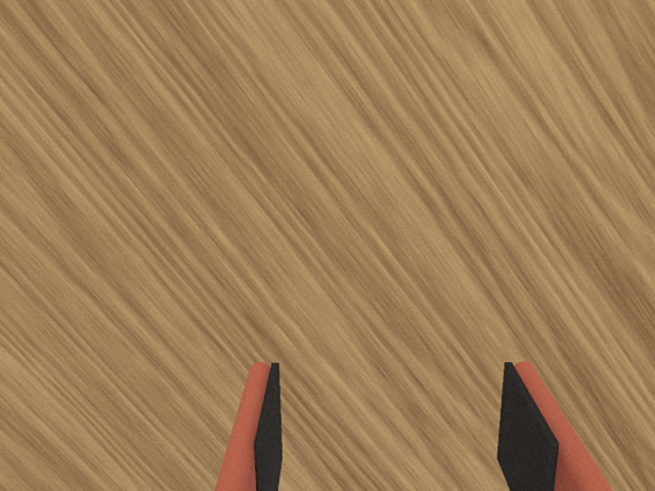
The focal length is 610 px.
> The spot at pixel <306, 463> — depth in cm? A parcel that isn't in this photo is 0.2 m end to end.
28.7 cm.
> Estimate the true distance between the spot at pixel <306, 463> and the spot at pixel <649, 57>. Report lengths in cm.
22.2 cm.
